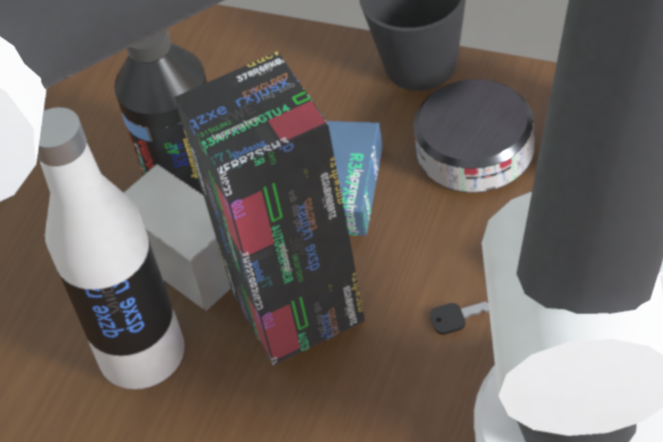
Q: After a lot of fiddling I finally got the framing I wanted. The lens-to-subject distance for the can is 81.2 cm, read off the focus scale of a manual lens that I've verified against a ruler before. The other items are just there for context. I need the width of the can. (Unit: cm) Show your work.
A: Depth = 81.2 cm (your figure)
Edges: (415, 141), (533, 129)
Size in the image = √((533 − 415)² + (141 − 129)²) = 119 px
Focal length ≈ 1530 px
Physical size = depth × size in the image / focal length = 81.2 × 119 / 1530 = 6.3 cm
